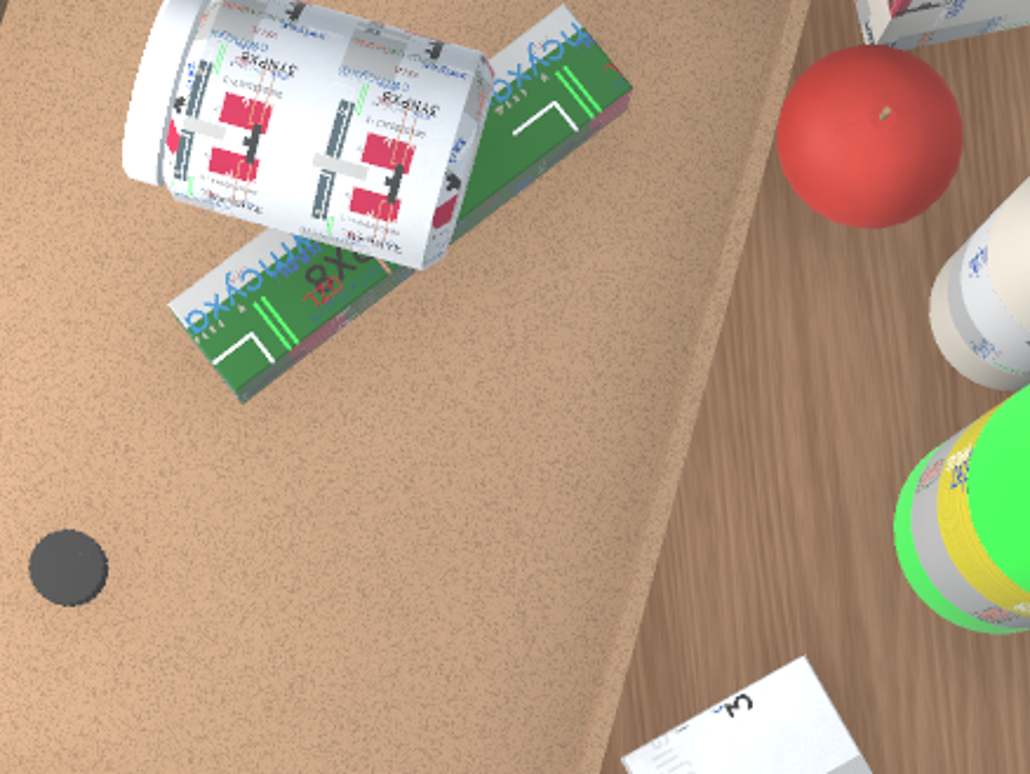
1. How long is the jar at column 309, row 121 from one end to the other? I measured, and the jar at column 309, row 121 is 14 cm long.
14 cm
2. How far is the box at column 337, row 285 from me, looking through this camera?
124 cm
